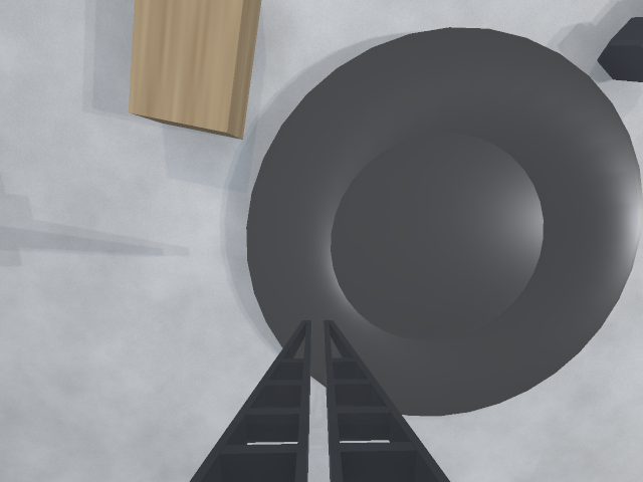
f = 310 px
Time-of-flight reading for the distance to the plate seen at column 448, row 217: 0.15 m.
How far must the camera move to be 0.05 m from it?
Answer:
0.1 m
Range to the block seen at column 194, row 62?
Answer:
0.113 m
